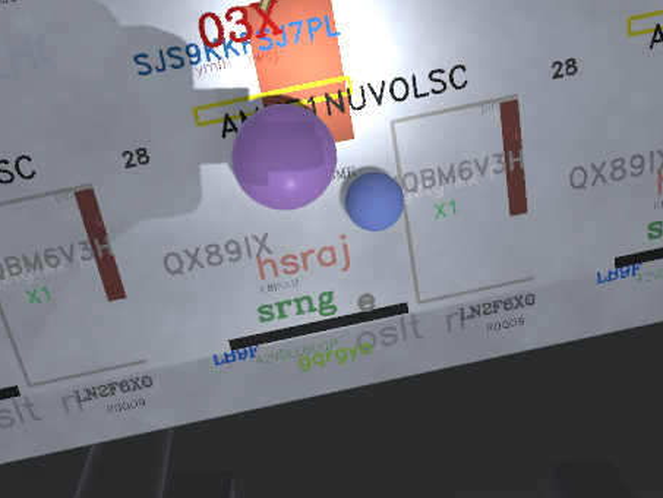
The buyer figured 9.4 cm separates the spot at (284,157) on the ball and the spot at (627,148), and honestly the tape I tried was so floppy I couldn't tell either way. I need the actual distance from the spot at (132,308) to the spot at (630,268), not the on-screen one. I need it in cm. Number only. 37.1
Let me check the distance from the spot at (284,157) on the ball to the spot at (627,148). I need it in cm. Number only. 25.6
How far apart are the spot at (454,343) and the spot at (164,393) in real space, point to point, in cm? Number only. 22.4
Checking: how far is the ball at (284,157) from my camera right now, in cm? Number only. 40.3
